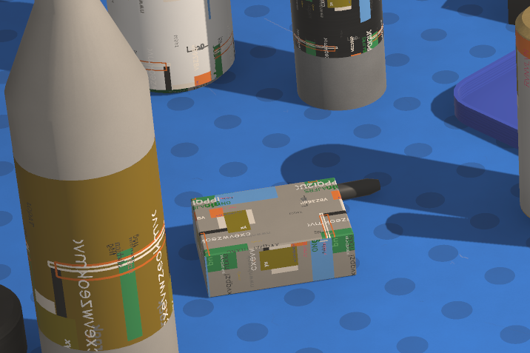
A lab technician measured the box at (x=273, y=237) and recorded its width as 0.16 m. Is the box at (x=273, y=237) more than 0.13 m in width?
yep
